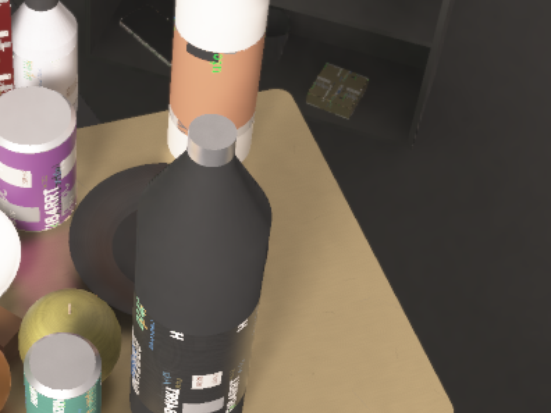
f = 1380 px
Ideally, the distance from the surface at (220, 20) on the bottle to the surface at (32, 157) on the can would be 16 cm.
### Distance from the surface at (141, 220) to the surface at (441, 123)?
about 165.4 cm

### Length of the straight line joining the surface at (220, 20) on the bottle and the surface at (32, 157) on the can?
about 18.6 cm

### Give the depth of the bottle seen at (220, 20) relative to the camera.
about 109.1 cm

